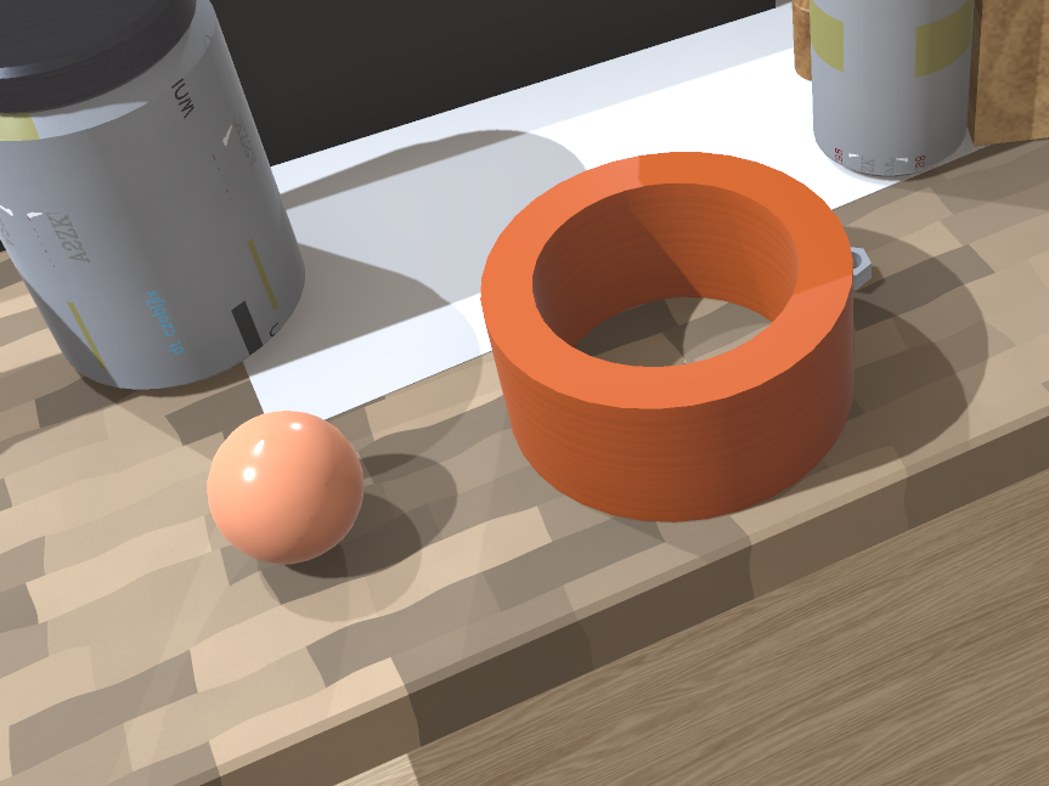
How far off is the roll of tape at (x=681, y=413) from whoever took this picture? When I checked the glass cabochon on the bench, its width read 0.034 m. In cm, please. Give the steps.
Real span ≈ 10.0 cm
Opposite edges: (499, 375), (853, 297)
Span in pixels = √((853 − 499)² + (375 − 297)²) = 362 px
Focal length ≈ 1510 px
Depth = focal length × real span / span in pixels = 1510 × 10.0 / 362 = 41.7 cm
